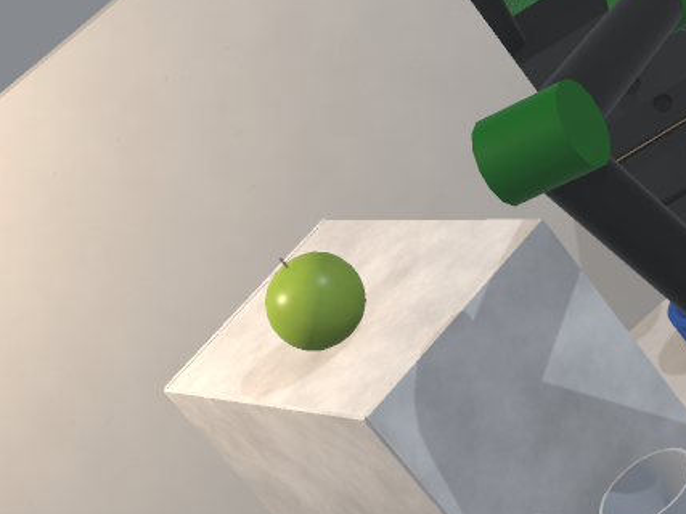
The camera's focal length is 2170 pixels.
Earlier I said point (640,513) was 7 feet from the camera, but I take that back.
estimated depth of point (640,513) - 6 feet
